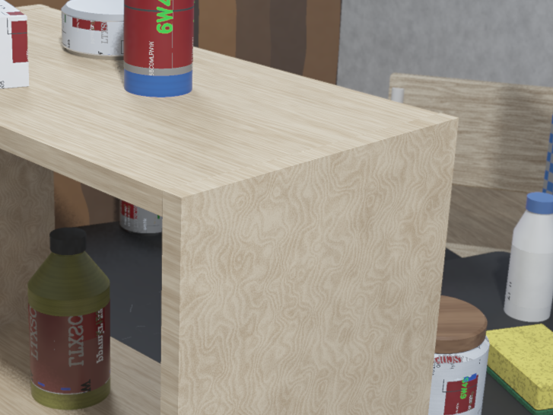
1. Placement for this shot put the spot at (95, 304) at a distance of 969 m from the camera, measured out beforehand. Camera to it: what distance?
That 969 m doesn't fit this picture. I'd estimate 969 millimetres.
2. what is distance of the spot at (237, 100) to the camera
about 797 millimetres
